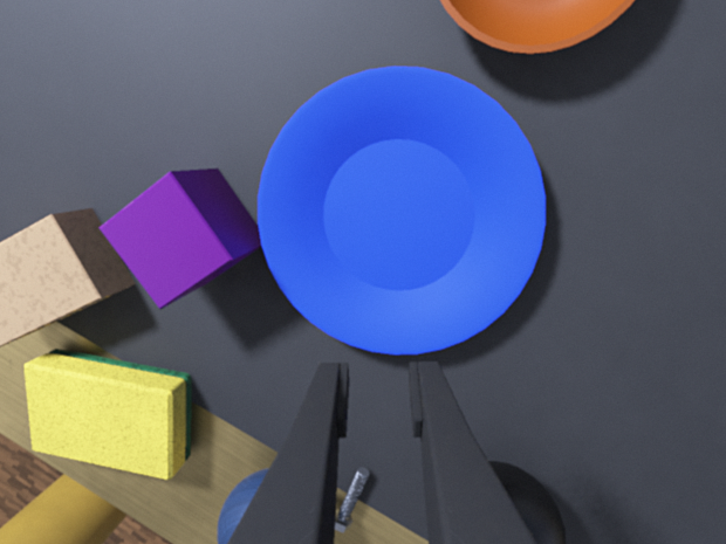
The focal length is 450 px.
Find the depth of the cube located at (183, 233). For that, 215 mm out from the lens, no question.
215 mm
